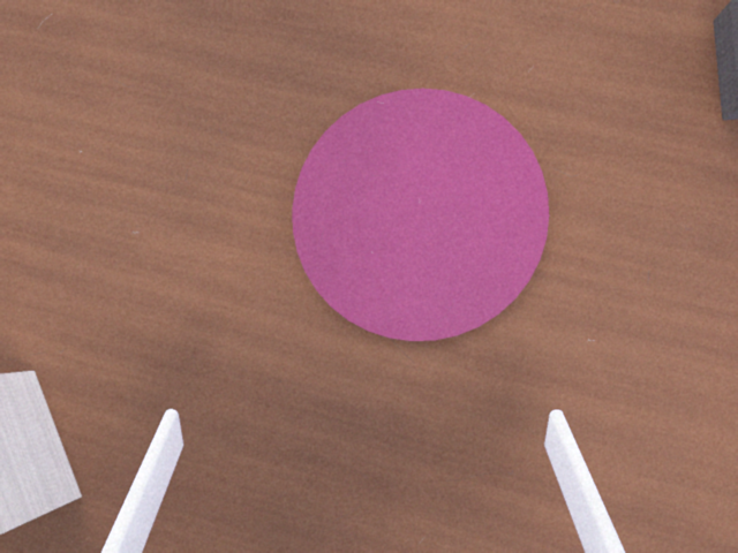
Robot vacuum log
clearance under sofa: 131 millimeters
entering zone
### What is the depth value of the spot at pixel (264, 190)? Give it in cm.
about 22.9 cm

